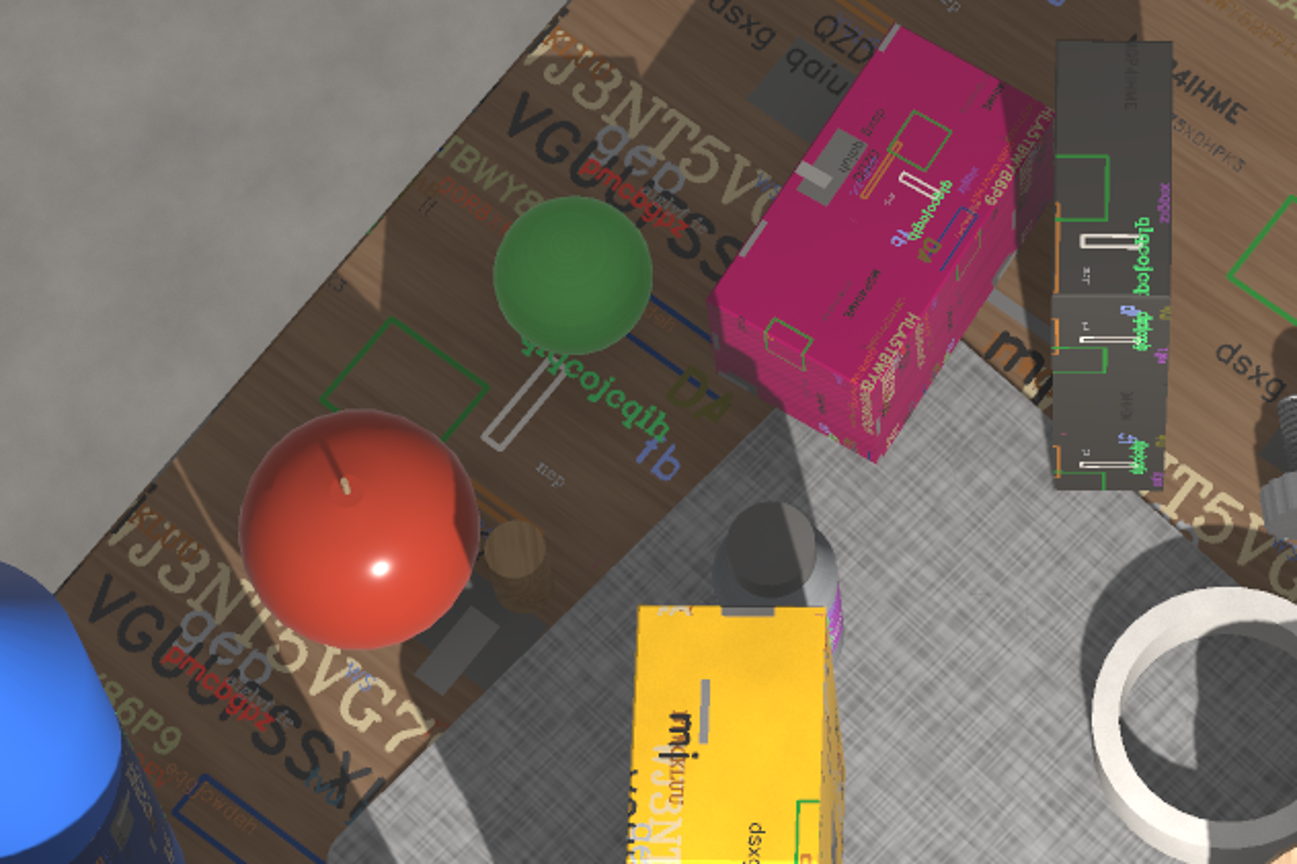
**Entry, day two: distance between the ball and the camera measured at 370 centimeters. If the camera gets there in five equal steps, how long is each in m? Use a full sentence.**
Going by the figure you gave, it's 0.74 meters.

